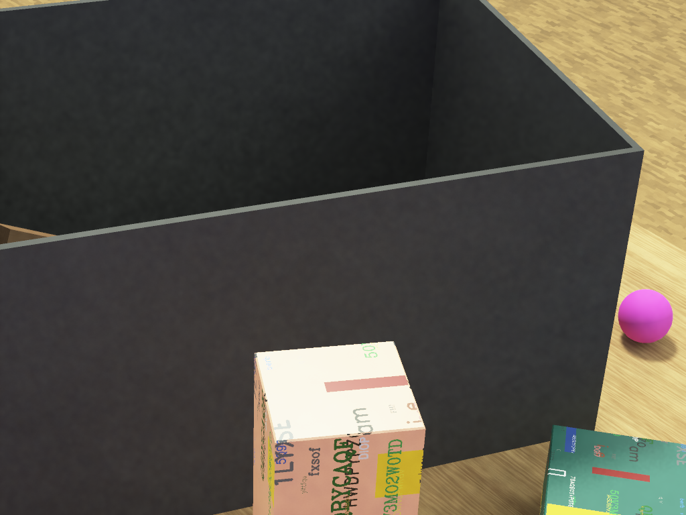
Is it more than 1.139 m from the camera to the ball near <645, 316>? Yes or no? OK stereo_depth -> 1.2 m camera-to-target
Yes.
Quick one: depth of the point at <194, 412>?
It's 0.979 m away.
